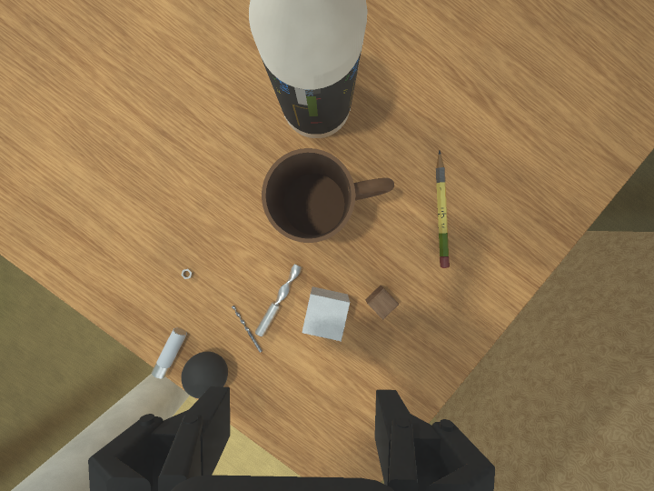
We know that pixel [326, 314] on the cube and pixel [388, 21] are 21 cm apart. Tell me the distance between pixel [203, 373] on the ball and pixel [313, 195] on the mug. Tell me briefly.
14.3 cm
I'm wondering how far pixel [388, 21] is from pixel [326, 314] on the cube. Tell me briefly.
21 cm, as you mentioned.
